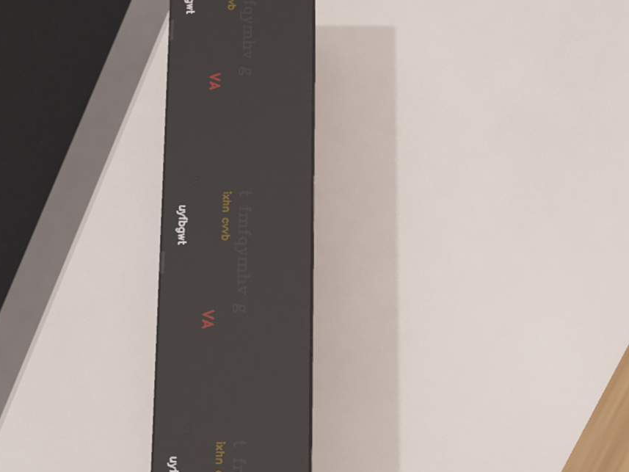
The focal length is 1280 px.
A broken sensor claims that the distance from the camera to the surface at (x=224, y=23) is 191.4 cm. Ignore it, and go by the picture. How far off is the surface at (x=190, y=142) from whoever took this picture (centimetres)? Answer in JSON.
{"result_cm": 36}
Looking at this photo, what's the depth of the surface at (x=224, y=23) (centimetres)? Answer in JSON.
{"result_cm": 37}
